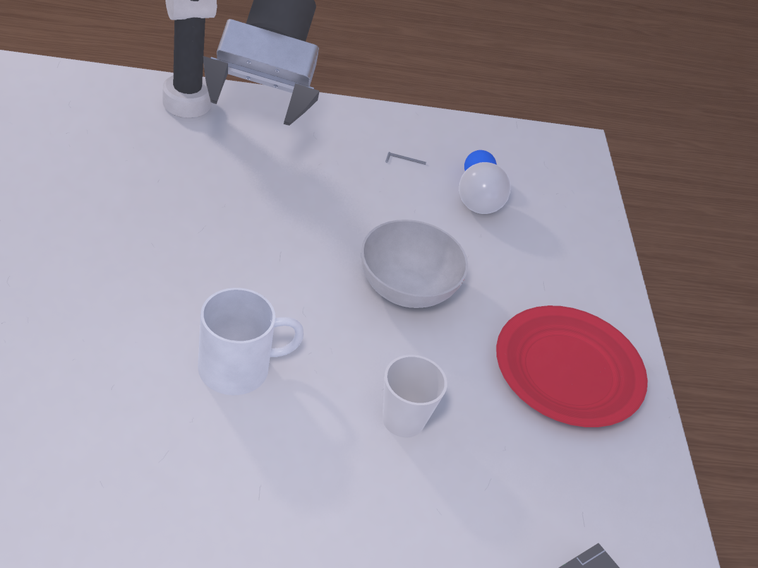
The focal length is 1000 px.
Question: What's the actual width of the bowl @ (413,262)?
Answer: 134 millimeters

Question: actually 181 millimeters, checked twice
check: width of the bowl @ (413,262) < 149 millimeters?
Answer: No

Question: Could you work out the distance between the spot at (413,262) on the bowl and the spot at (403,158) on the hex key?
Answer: 299 millimeters

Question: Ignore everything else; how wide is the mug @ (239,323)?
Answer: 155 millimeters

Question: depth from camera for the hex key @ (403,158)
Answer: 1987 millimeters

